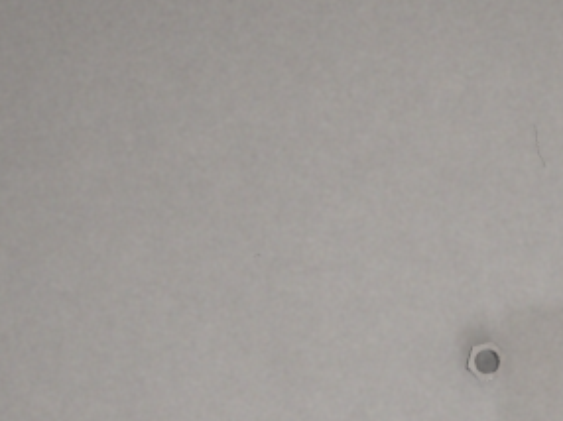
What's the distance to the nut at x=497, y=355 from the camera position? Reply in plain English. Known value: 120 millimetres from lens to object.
The z-distance from the camera to the nut at x=497, y=355 is 120 millimetres.
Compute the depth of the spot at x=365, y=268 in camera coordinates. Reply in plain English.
The range from the camera to the spot at x=365, y=268 is 133 millimetres.
